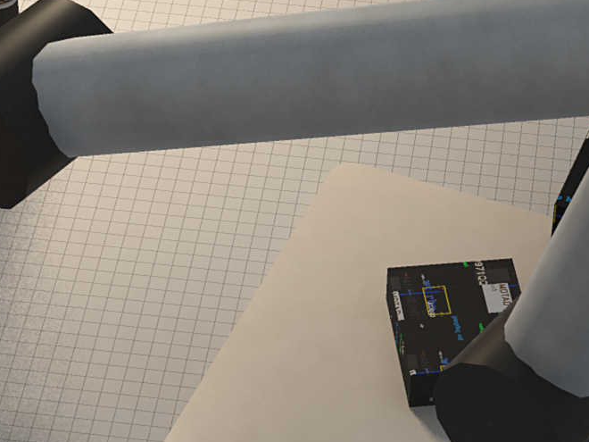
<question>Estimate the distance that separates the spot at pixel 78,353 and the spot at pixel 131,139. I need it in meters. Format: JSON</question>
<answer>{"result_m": 0.29}</answer>
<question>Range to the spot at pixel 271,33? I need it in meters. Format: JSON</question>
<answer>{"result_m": 1.21}</answer>
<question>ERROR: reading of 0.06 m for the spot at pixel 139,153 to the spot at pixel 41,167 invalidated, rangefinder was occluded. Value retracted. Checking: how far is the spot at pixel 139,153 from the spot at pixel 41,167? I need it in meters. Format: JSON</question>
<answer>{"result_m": 0.38}</answer>
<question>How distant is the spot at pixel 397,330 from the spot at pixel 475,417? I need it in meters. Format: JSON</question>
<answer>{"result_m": 0.23}</answer>
